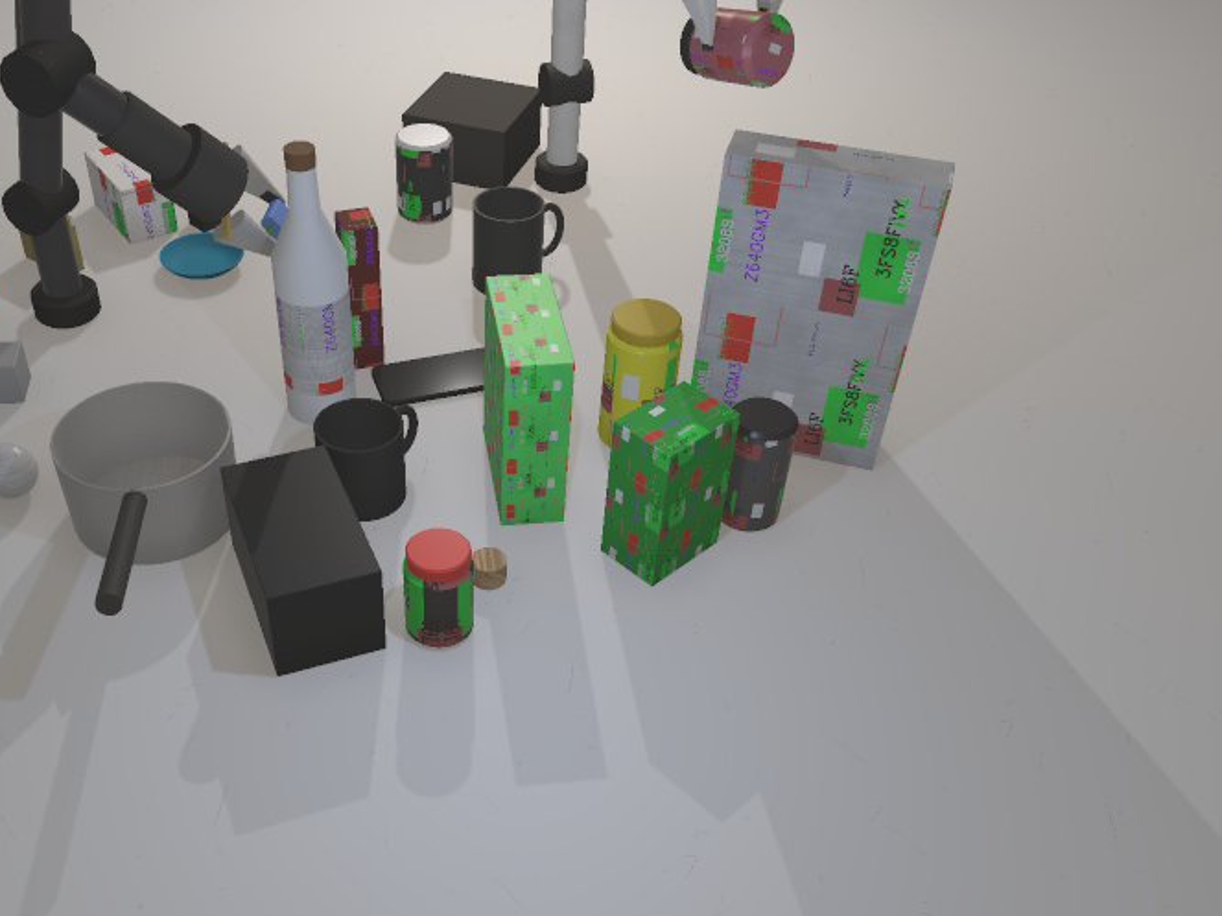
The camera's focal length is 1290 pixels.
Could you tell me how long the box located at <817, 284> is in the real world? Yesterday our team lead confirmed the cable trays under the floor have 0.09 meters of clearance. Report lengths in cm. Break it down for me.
Depth ≈ 127.4 cm
Edges: (794, 454), (842, 146)
Apparent span = √((842 − 794)² + (454 − 146)²) = 312 px
Actual span = depth × apparent span / focal length = 127.4 × 312 / 1290 = 30.8 cm
